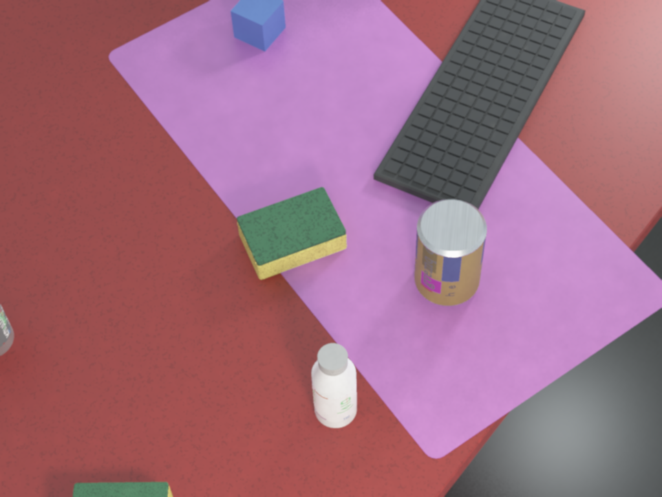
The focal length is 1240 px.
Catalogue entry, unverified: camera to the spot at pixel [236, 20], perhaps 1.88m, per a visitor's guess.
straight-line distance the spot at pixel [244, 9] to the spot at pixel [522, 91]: 0.37m
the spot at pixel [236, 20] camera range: 1.58m
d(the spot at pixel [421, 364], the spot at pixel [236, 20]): 0.53m
